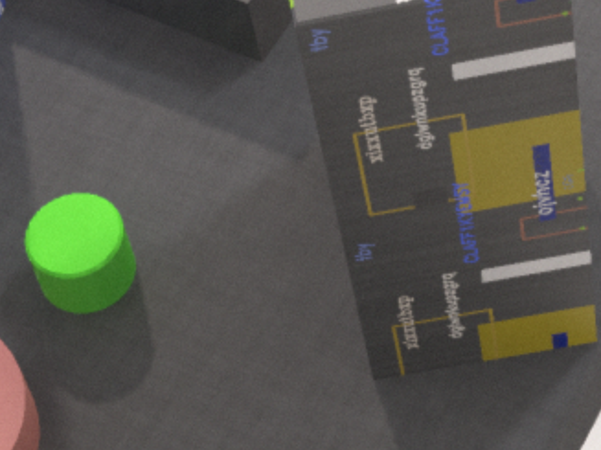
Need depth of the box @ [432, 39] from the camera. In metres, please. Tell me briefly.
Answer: About 0.567 m.
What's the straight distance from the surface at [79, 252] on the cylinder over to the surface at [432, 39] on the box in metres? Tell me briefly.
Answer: 0.178 m or so.
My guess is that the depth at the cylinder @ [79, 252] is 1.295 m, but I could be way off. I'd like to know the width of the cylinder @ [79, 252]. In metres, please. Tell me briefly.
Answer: I'd estimate 0.029 m.
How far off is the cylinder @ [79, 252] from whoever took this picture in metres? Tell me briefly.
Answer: Close to 0.709 m.
